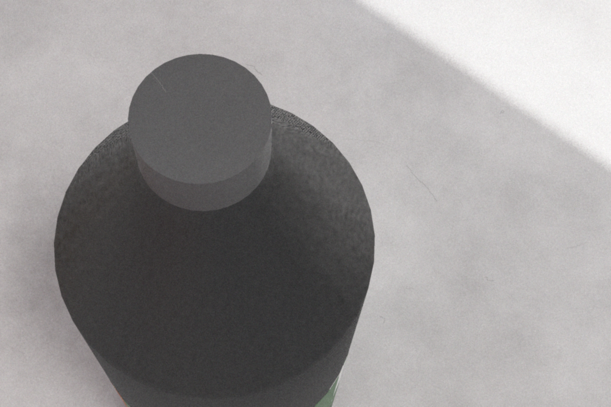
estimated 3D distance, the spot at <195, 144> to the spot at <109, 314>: 7.1 centimeters
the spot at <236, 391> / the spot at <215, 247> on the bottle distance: 5.2 centimeters
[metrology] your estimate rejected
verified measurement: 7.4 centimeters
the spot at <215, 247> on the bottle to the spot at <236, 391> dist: 7.4 centimeters
